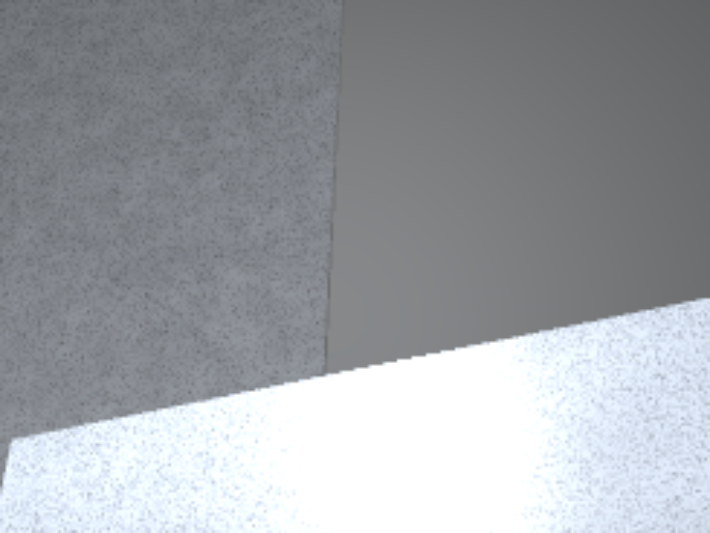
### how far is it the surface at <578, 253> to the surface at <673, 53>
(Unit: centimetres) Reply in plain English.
roughly 14.8 cm

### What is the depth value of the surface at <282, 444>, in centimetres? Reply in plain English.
Depth: 47.5 cm.

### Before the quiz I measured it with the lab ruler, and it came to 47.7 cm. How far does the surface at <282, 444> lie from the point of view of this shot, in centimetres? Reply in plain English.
47.7 cm.

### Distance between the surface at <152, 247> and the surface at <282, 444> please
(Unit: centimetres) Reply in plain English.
It comes to 133.2 cm.

